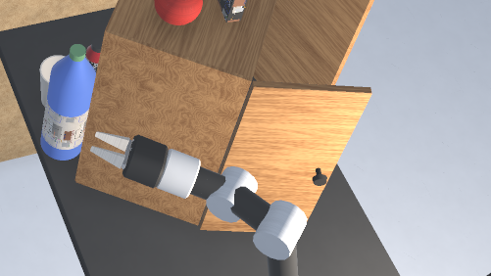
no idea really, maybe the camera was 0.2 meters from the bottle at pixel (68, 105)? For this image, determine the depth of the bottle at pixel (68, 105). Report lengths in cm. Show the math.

Actual size ≈ 8.3 cm
Opposite edges: (47, 97), (90, 106)
Apparent size = √((90 − 47)² + (106 − 97)²) = 44 px
Focal length ≈ 1180 px
Depth = focal length × actual size / apparent size = 1180 × 8.3 / 44 = 222.6 cm
